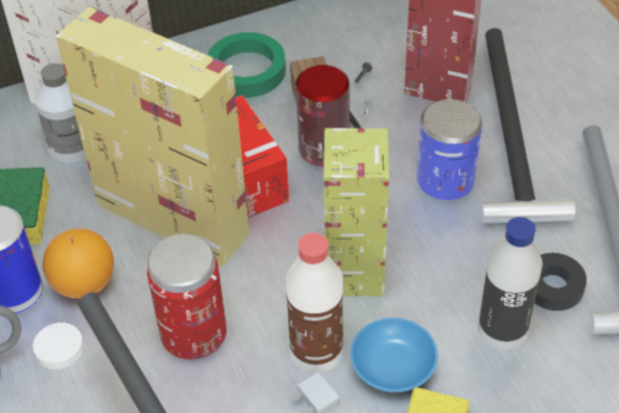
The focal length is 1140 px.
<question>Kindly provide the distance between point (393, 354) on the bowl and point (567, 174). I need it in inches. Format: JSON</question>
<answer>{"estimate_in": 14}</answer>
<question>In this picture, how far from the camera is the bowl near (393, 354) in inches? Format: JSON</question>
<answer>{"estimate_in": 49.8}</answer>
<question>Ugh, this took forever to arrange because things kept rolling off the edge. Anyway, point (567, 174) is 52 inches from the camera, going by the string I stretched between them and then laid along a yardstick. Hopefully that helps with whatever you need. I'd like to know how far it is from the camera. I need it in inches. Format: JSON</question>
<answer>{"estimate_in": 52}</answer>
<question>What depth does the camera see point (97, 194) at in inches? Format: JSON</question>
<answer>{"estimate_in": 50.7}</answer>
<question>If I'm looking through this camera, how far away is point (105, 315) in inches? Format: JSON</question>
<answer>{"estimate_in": 41.4}</answer>
